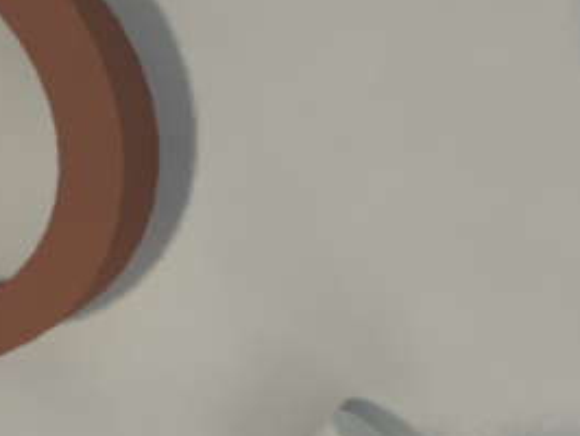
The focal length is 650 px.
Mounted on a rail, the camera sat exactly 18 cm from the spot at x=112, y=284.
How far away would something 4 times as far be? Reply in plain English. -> That comes to 72 cm.
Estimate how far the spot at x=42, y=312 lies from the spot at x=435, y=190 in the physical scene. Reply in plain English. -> I get 10 cm.
